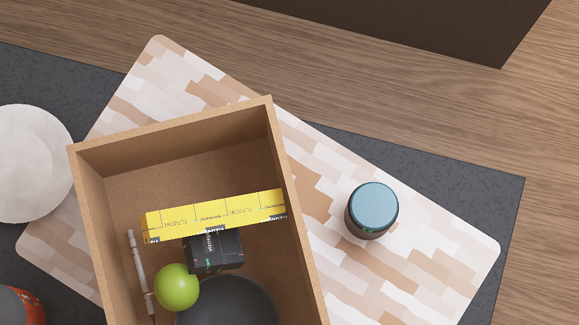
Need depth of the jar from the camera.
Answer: 152 cm
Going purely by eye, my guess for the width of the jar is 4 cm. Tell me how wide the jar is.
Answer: 7 cm
